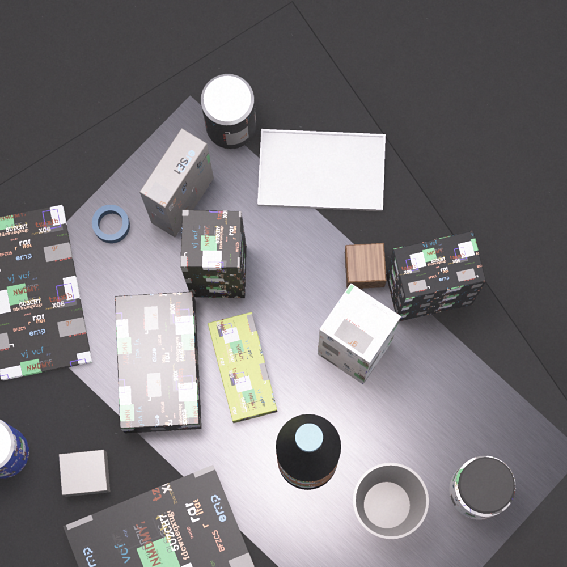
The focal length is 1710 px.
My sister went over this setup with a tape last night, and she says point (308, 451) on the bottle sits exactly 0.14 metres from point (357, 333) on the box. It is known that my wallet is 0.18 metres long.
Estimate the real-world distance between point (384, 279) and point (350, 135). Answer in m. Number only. 0.16
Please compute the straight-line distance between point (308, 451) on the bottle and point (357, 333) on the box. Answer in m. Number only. 0.14
